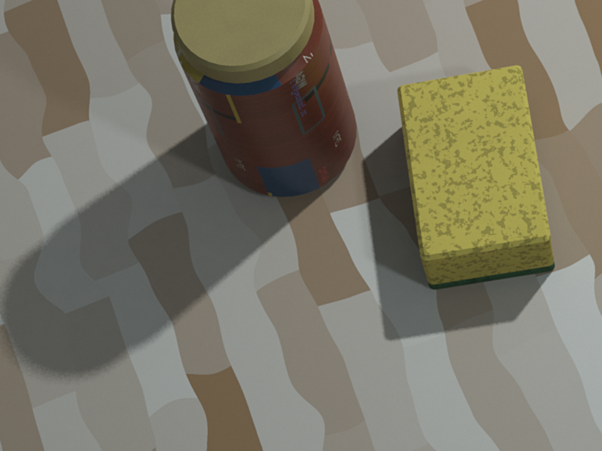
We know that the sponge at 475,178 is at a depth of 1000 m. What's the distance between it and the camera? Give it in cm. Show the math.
1000 m can't be right, so I'll go by the picture.
Physical size: about 6.1 cm
Endpoints: (411, 188), (539, 167)
Apparent size = sqrt((539 - 411)^2 + (188 - 167)^2) = 130 px
Focal length: about 2140 px
Depth = focal length * physical size / apparent size = 2140 * 6.1 / 130 = 100.4 cm
